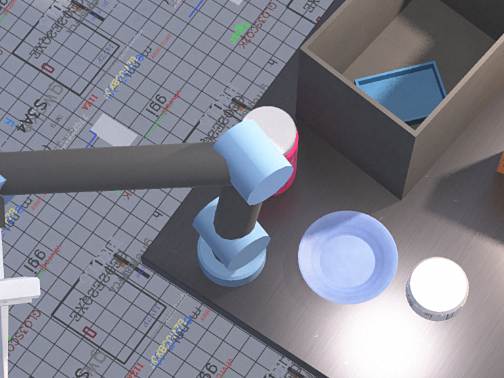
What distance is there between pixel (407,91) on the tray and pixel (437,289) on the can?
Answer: About 32cm
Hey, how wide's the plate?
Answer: About 14cm
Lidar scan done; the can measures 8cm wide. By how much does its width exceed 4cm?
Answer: 4cm
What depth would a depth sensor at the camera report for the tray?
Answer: About 223cm
